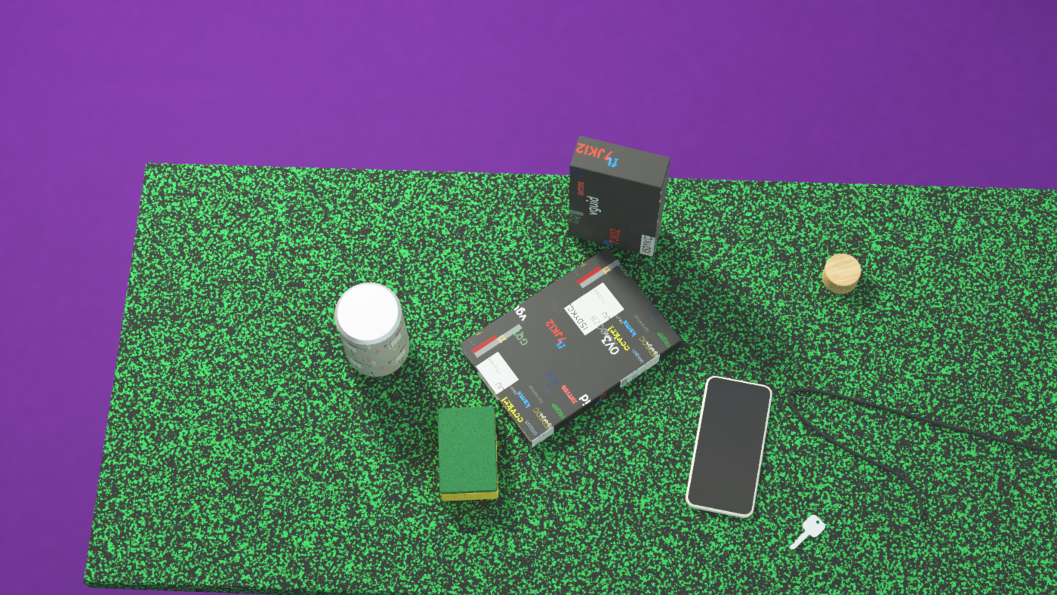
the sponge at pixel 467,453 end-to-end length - 0.1 metres
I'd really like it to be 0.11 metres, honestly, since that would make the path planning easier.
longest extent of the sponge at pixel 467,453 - 0.1 metres
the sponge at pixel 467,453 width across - 0.06 metres
